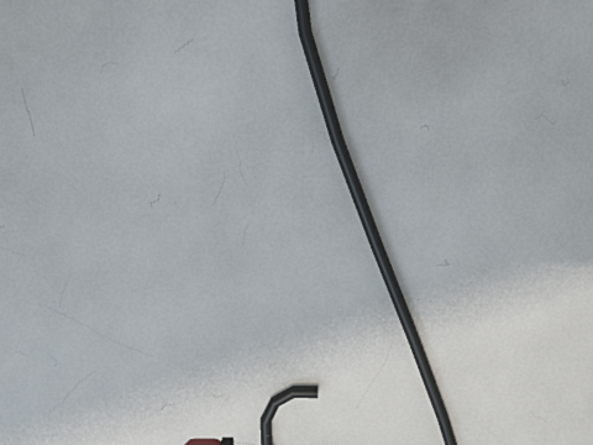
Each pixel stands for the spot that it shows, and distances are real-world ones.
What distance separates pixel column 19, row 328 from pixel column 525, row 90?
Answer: 15.2 cm
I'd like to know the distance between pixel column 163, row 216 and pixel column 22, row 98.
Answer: 4.7 cm
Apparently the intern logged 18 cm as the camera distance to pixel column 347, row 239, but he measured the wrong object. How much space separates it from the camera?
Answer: 19.5 cm
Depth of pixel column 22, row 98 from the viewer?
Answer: 18.2 cm
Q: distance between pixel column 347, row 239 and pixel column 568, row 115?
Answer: 6.6 cm
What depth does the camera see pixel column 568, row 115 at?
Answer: 18.9 cm
